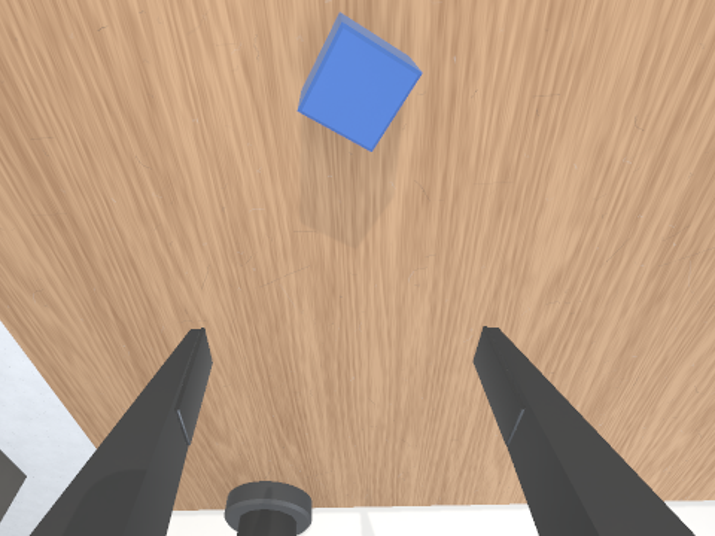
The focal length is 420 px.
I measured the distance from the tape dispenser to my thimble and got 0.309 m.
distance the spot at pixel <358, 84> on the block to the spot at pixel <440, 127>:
0.062 m.
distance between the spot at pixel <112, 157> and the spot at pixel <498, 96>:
0.192 m.
